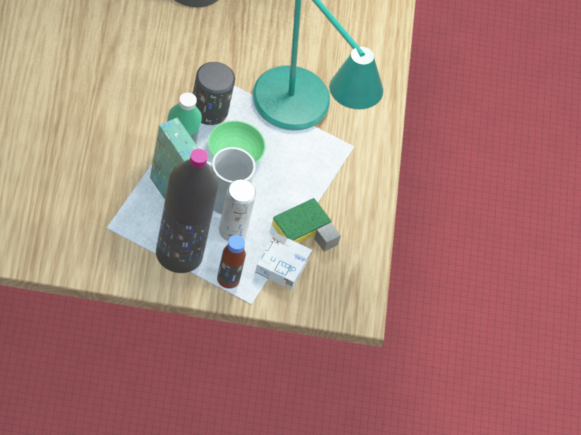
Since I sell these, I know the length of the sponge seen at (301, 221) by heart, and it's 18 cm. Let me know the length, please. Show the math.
Real size ≈ 18.0 cm (your figure)
Answer: 18.0 cm
